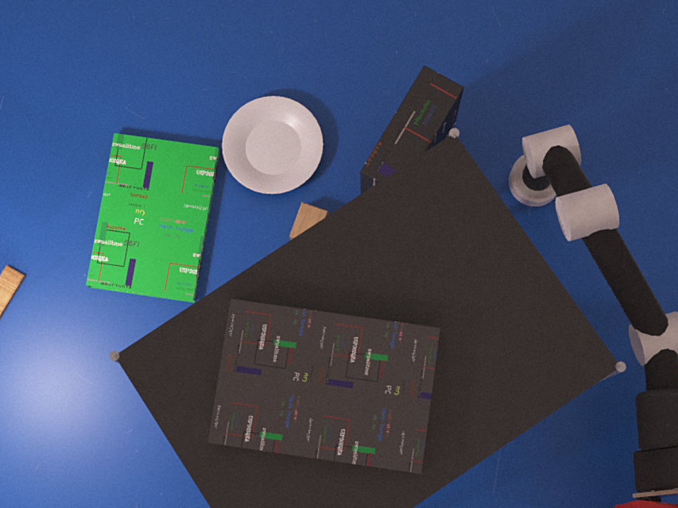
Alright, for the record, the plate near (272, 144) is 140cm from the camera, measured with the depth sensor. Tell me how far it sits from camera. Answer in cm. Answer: 140cm
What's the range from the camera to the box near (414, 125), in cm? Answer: 122.8cm
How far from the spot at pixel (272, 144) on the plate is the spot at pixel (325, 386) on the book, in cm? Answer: 52.7cm
